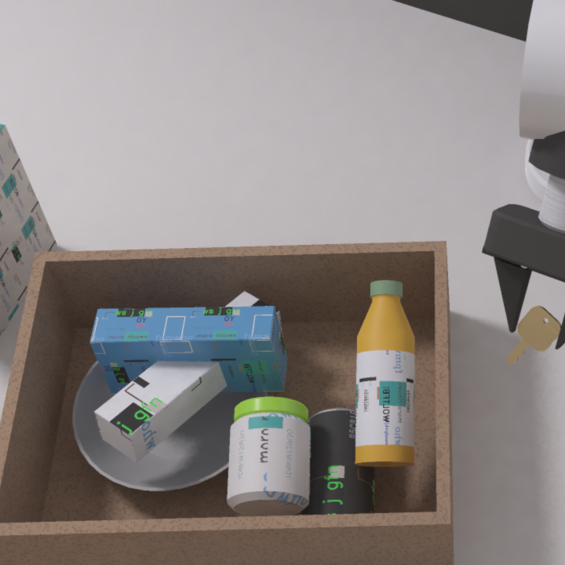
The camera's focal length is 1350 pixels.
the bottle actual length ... 6.8 inches
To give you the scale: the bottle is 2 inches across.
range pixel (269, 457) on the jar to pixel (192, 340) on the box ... 5.3 inches
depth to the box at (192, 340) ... 47.9 inches
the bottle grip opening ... 2 inches
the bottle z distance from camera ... 46.9 inches
